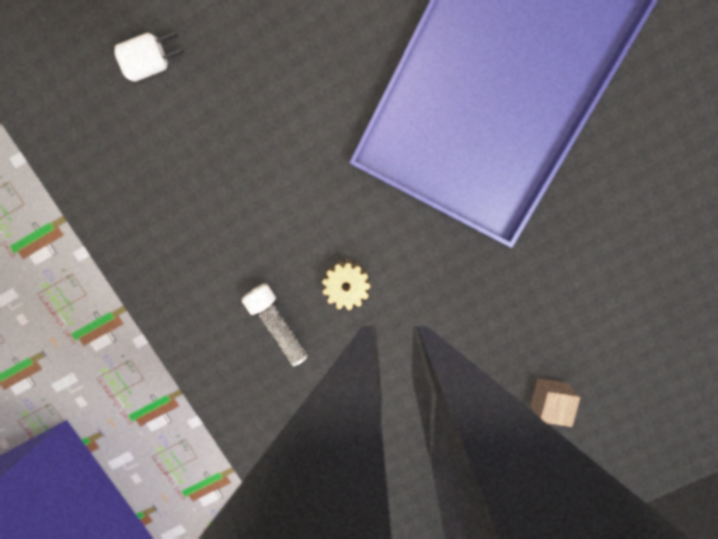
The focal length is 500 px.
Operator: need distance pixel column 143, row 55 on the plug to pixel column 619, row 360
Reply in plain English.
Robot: Pixel column 143, row 55 on the plug and pixel column 619, row 360 are 46.7 cm apart.
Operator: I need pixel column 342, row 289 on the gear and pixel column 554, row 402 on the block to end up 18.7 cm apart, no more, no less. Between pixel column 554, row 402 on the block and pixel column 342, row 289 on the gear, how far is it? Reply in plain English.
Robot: Going straight from pixel column 342, row 289 on the gear to pixel column 554, row 402 on the block covers 20.3 cm.
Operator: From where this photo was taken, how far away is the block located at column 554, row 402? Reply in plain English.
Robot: Seen from the camera, the block located at column 554, row 402 lies at a depth of 42.8 cm.
